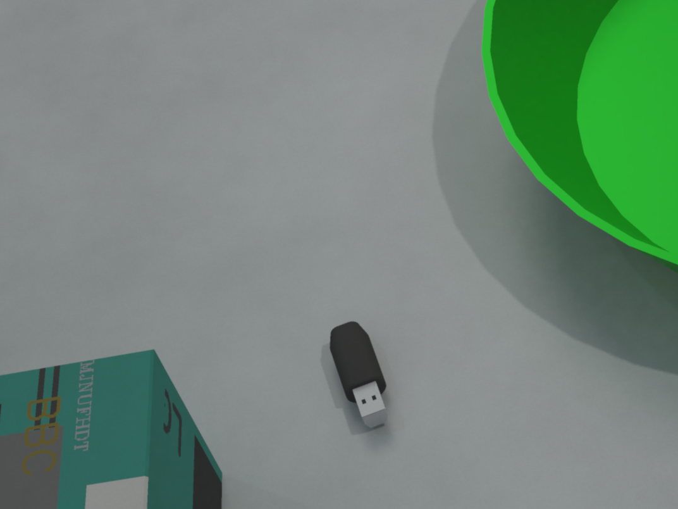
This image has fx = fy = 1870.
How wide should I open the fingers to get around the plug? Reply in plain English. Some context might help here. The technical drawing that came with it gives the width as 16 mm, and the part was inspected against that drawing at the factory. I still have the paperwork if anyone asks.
From what you told me, 16 mm.
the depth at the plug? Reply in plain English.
728 mm from the camera.
